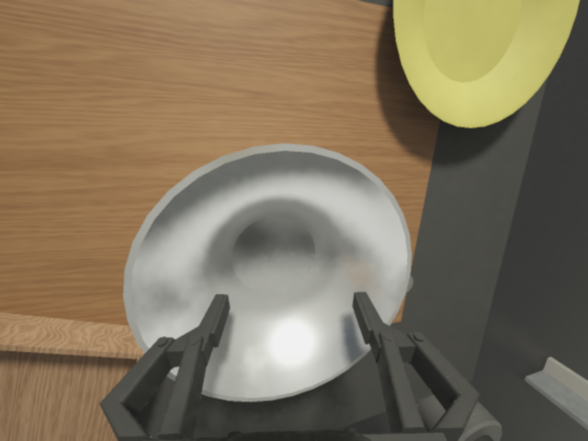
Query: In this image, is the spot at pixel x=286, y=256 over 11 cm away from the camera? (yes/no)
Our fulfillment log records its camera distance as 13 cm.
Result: Yes
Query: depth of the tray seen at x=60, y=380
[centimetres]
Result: Roughly 12 cm
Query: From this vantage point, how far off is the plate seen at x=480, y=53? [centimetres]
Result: Roughly 12 cm
